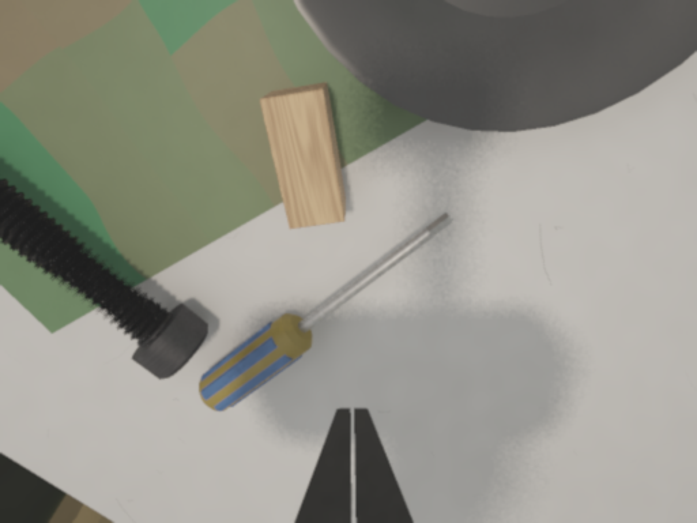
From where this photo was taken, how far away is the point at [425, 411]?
Approximately 23.9cm.

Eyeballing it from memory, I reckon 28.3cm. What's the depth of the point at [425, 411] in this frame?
Approximately 23.9cm.

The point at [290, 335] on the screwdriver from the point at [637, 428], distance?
Approximately 19.7cm.

